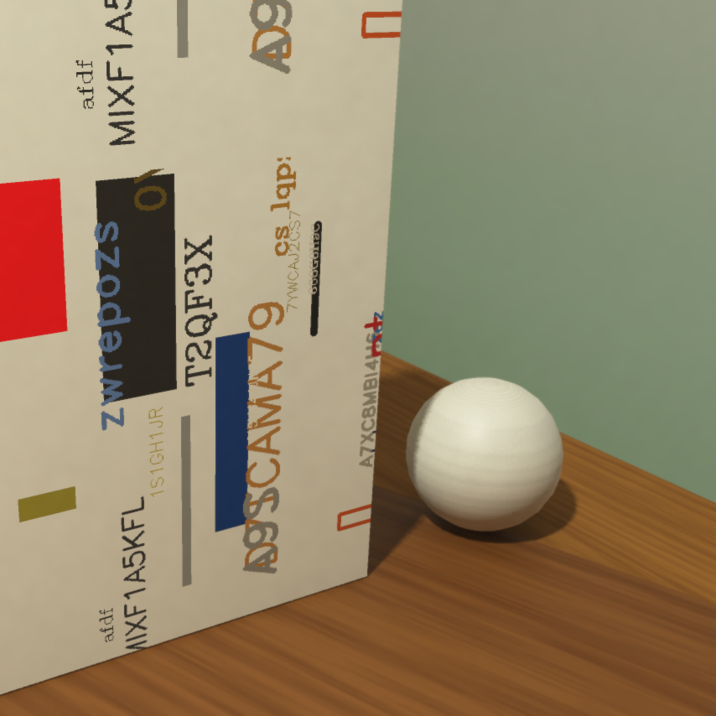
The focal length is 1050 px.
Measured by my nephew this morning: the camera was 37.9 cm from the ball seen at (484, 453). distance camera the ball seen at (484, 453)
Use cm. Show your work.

Distance = 37.9 cm (as stated)
There's nothing to calculate: the depth is 37.9 cm.
